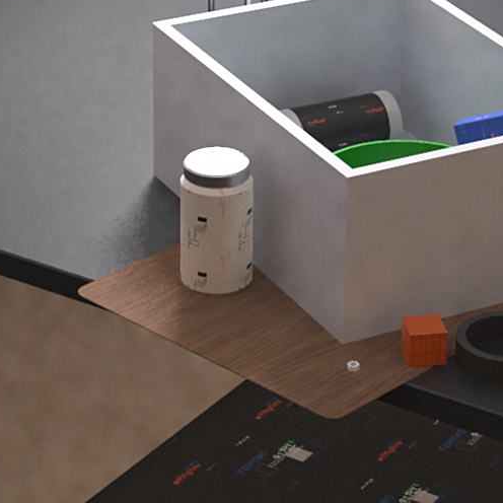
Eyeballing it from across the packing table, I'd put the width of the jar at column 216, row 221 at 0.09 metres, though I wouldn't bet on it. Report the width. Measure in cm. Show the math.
Distance from the camera: about 236.0 cm
Edge pixels: (181, 222), (252, 222)
Size in pixels = 252 - 181 = 71 px
Focal length: about 2520 px
True size = distance from the camera * size in pixels / focal length = 236.0 * 71 / 2520 = 6.6 cm
